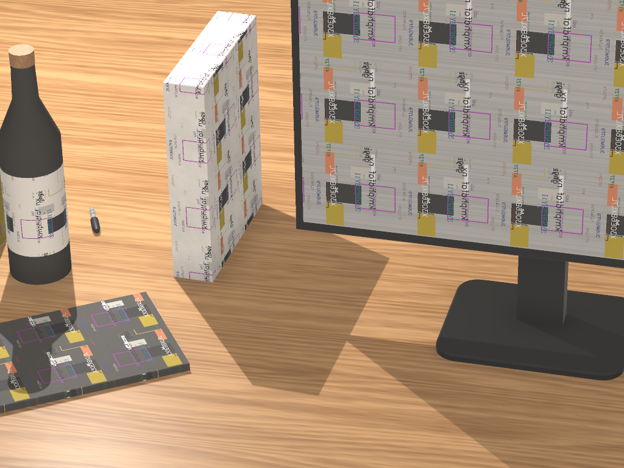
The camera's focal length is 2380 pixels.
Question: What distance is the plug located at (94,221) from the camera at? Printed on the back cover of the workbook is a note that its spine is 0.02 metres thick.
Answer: roughly 3.02 metres

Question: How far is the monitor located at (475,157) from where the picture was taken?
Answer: roughly 2.7 metres

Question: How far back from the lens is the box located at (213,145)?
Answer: roughly 2.84 metres

